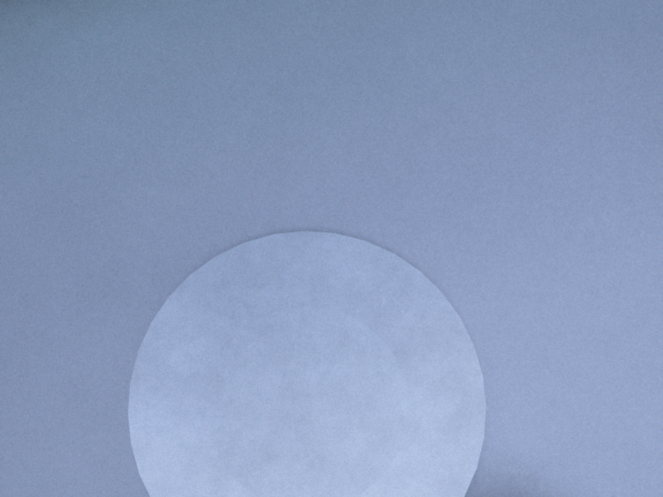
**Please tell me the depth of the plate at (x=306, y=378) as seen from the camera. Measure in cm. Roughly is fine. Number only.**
65

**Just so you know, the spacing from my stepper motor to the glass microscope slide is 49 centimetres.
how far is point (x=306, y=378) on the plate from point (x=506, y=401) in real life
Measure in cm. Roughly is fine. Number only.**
13

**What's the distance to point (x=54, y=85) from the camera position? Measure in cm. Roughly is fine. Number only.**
66

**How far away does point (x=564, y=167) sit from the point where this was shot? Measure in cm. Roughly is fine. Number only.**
66

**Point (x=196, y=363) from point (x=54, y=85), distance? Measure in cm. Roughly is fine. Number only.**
21

